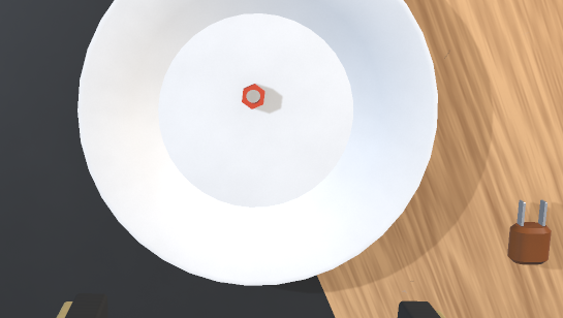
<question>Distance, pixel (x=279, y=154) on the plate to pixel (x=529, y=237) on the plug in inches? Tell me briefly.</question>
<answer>approx 6.2 inches</answer>
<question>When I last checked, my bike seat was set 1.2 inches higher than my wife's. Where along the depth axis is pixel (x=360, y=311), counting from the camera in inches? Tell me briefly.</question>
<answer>Looks like 16.6 inches.</answer>
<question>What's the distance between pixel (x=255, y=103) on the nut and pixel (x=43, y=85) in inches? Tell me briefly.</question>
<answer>Just about 5.1 inches.</answer>
